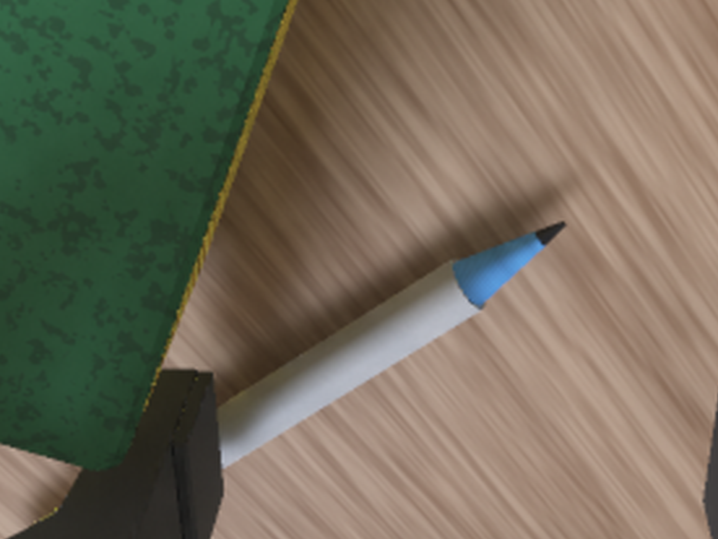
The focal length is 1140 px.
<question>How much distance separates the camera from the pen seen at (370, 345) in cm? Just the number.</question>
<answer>15.4</answer>
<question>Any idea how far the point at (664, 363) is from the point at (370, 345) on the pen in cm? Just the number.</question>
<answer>4.2</answer>
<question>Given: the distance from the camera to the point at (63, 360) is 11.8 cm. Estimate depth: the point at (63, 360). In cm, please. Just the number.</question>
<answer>11.8</answer>
